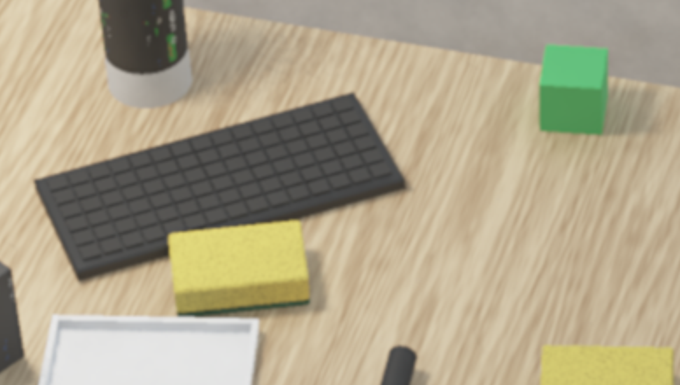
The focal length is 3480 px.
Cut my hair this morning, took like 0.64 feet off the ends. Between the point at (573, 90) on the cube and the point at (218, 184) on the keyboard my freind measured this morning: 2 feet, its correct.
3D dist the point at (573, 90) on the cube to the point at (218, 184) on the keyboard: 2 feet
